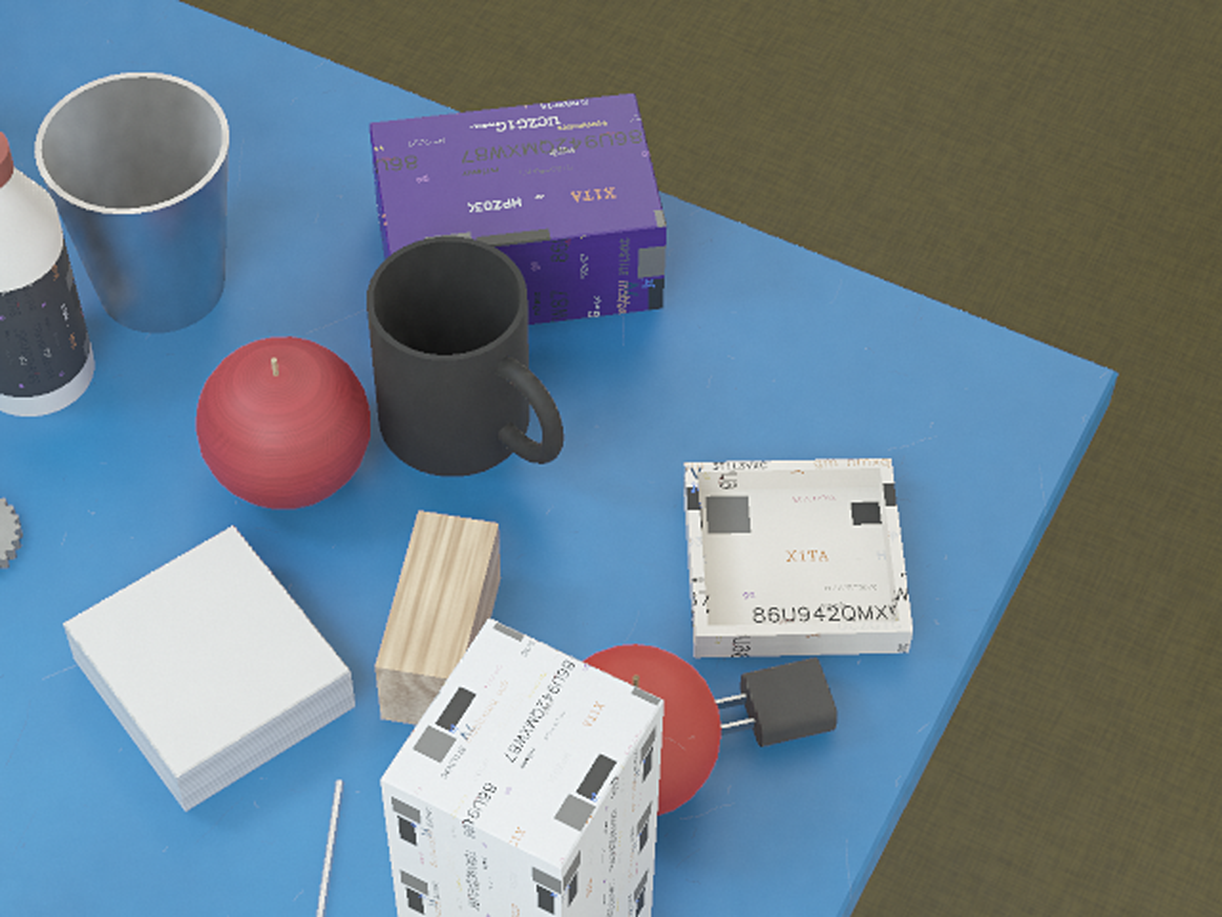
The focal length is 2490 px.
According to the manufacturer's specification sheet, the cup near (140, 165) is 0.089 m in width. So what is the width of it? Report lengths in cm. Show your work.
Real span = 8.9 cm (from the question)
Answer: 8.9 cm
